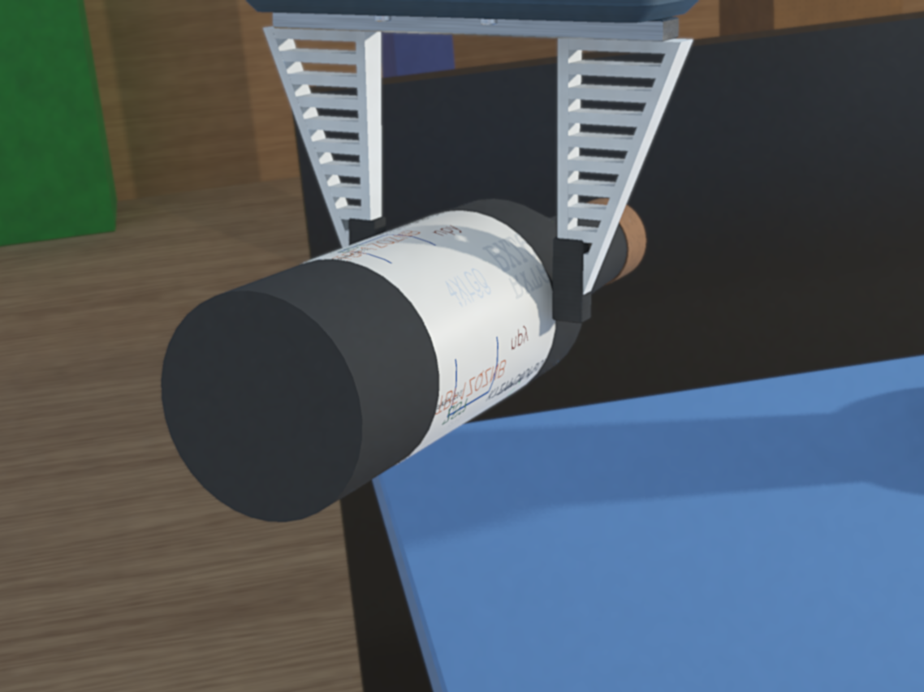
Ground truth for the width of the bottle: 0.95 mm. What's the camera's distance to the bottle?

About 402 mm.

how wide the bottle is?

I think there's been a mix-up: it looks like 58 mm, not 0.95 mm.

